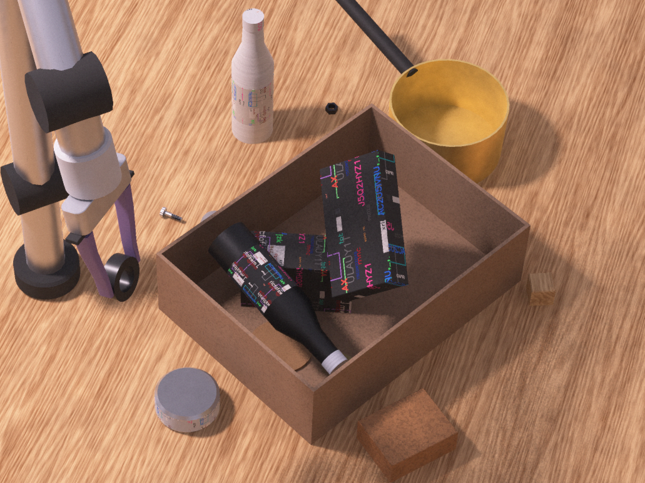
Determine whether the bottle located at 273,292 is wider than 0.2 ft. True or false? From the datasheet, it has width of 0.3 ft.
True
